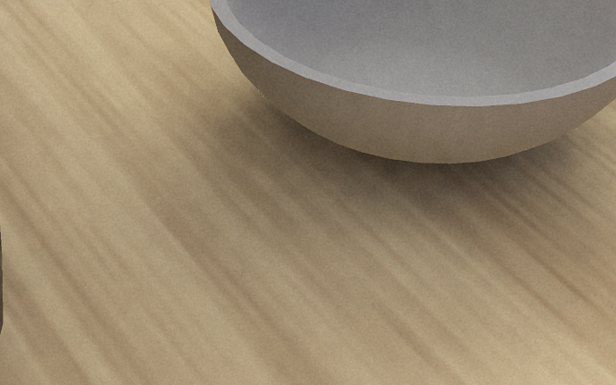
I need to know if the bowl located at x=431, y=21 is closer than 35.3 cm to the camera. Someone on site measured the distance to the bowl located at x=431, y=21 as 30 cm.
yes
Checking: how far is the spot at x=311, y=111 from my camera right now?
24.4 cm
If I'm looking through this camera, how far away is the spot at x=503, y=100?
23.5 cm
